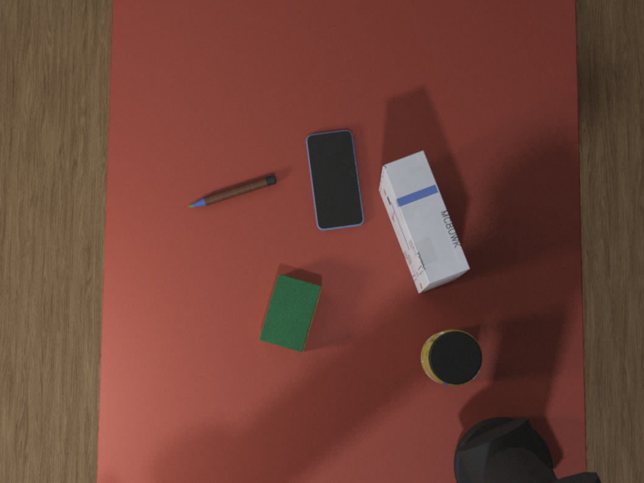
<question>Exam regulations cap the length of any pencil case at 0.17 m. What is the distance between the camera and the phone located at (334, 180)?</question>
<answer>1.47 m from the camera.</answer>
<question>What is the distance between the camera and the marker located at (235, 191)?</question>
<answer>Depth: 1.47 m.</answer>
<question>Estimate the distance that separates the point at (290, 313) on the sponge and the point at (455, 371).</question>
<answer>Somewhere around 0.26 m.</answer>
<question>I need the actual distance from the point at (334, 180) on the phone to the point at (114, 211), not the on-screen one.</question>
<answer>Looks like 0.33 m.</answer>
